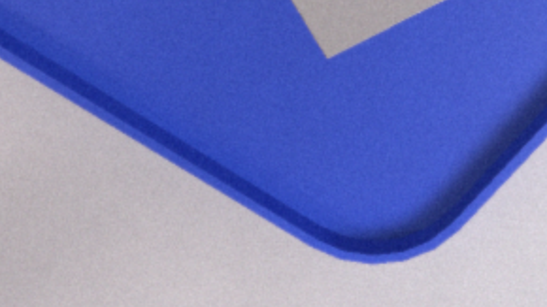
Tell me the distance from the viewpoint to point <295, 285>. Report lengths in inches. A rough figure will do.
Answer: 15
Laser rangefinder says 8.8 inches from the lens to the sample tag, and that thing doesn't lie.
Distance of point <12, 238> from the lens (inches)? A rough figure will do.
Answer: 15
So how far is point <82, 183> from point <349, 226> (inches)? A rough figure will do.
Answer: 4
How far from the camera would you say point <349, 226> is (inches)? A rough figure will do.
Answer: 14
